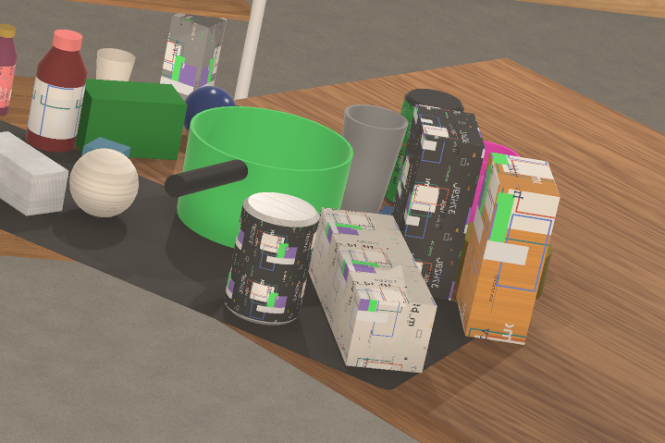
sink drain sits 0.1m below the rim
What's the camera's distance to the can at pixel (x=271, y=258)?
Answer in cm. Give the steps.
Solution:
Actual size ≈ 12.6 cm
Endpoints: (258, 323), (284, 194)
Size in pixels = √((284 - 258)² + (323 - 194)²) = 132 px
Focal length ≈ 2830 px
Depth = focal length · actual size / size in pixels = 2830 · 12.6 / 132 = 270.1 cm
